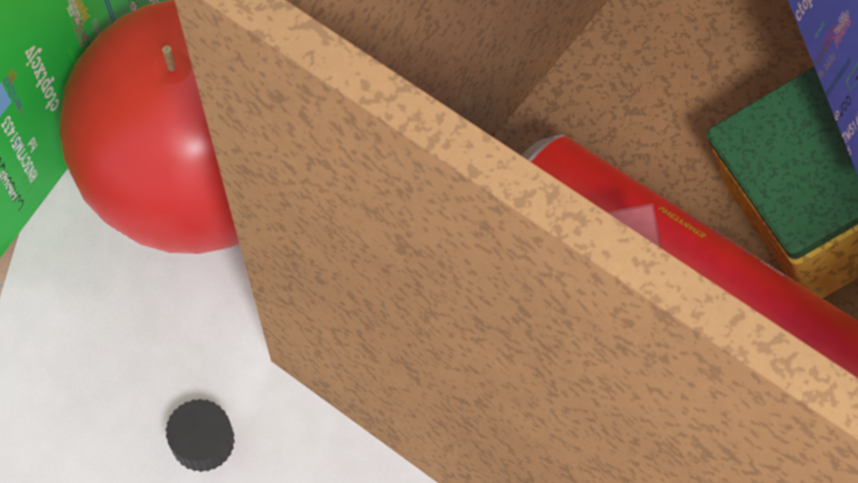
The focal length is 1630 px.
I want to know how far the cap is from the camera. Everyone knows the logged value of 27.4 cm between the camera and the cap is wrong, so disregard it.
50.8 cm

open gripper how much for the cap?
2 cm

